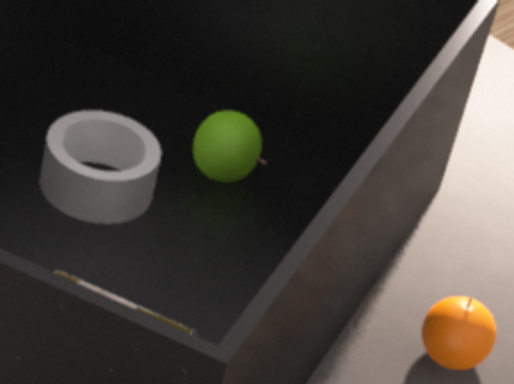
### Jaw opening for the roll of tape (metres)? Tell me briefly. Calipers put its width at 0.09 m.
The stated value is 0.09 m.

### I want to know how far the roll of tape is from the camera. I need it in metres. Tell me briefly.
1.78 m from the camera.

